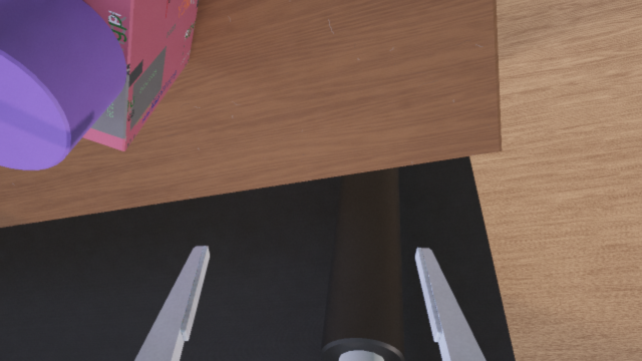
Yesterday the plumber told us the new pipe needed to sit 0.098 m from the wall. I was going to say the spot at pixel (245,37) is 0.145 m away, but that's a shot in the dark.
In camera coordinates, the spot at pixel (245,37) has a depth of 0.245 m.
